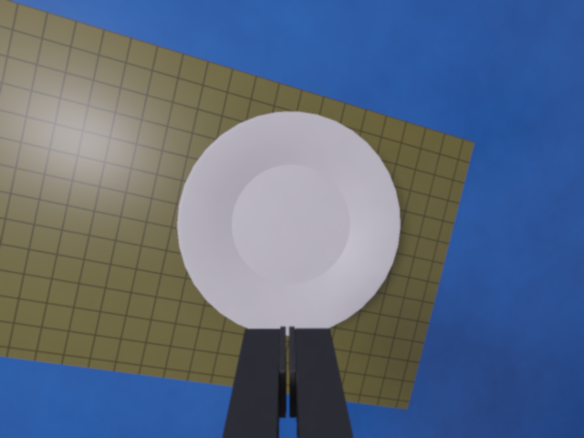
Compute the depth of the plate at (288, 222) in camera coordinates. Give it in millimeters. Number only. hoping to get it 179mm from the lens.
229

